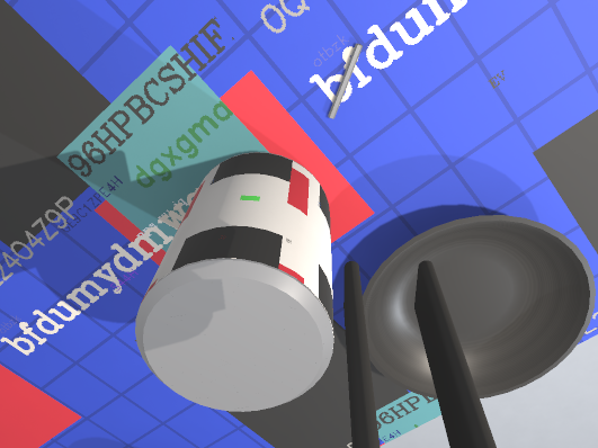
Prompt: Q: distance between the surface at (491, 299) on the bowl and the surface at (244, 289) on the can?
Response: 0.188 m

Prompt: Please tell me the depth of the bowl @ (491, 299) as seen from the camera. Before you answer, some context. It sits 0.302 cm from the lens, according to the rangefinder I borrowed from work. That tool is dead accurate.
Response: That 0.302 cm doesn't fit this picture. I'd estimate 0.302 m.

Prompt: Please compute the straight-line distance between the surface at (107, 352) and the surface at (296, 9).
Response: 0.245 m

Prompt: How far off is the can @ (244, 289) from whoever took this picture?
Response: 0.174 m

